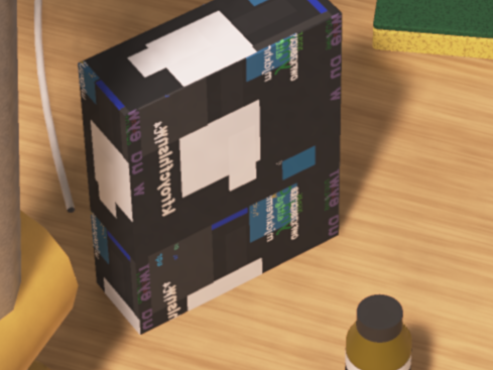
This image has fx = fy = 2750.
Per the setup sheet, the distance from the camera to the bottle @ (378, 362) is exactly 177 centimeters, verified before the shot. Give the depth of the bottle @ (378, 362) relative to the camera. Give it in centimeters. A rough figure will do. 177 centimeters
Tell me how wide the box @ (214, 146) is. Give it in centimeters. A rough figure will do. Roughly 18 centimeters
